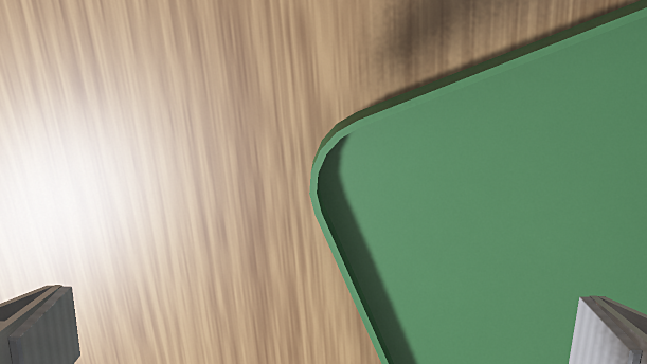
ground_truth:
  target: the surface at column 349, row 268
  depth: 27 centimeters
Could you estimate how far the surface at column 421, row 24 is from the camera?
24 centimeters.
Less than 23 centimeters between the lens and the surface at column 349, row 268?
No.
